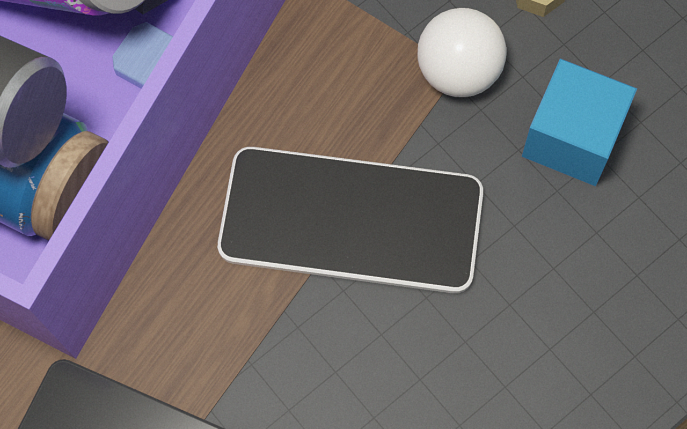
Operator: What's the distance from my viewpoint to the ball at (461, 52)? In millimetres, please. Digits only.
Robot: 838
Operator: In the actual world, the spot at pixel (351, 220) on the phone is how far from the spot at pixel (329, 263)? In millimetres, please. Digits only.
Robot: 32
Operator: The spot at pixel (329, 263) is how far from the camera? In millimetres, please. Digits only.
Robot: 844
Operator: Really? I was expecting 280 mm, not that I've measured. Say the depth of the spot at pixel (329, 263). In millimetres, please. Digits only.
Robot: 844
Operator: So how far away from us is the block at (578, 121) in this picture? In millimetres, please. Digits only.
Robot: 827
